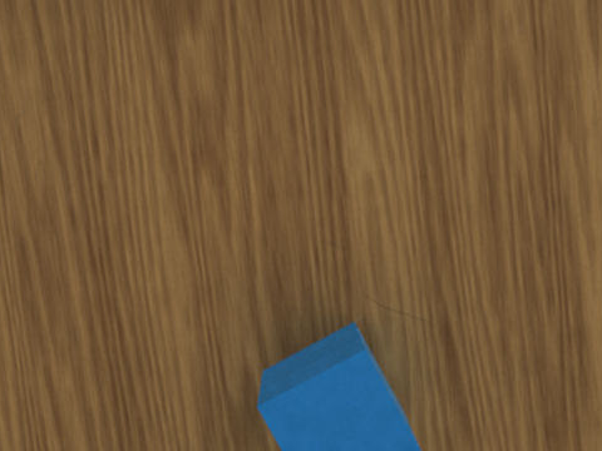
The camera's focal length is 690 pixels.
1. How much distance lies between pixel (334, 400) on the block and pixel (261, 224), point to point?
approx. 56 mm
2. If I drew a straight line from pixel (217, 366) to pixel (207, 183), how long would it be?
approx. 55 mm
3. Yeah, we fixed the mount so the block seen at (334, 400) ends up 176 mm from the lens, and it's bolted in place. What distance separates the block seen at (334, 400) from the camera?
176 mm
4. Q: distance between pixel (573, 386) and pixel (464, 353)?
approx. 35 mm
